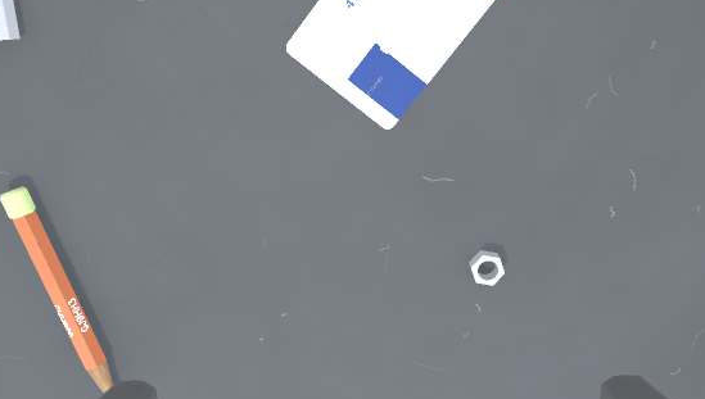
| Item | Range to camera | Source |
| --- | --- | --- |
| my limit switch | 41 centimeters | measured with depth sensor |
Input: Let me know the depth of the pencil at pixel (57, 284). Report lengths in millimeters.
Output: Estimated at 297 mm.
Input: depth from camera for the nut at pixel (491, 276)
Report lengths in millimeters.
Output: Somewhere near 300 mm.
